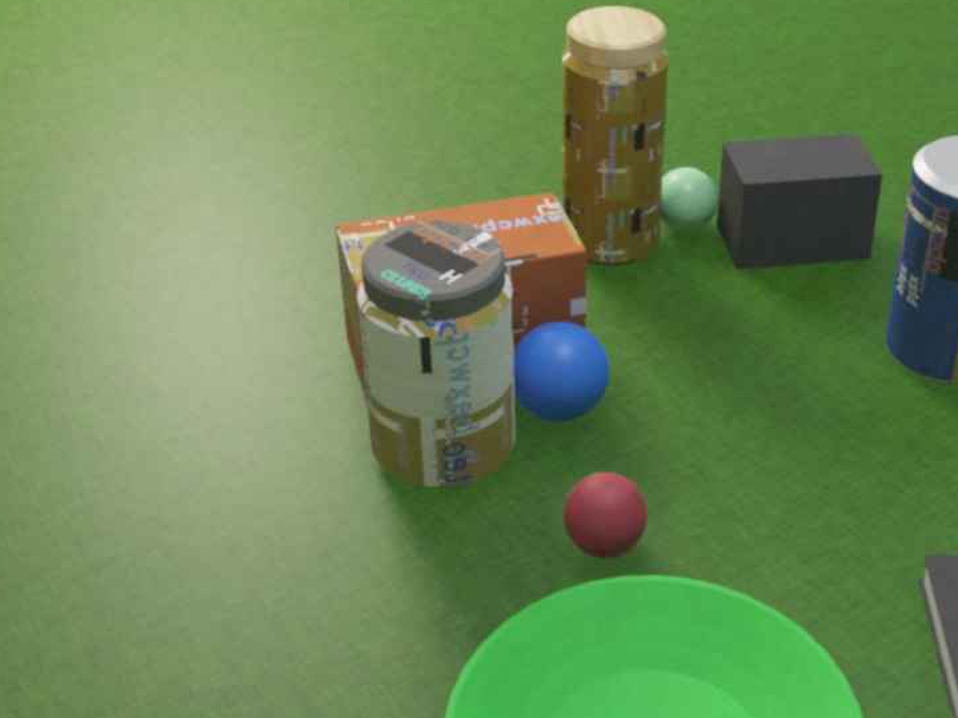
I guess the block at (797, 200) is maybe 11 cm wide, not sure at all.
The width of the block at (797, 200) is 9.7 cm.
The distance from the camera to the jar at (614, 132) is 81 cm.
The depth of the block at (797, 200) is 84.7 cm.
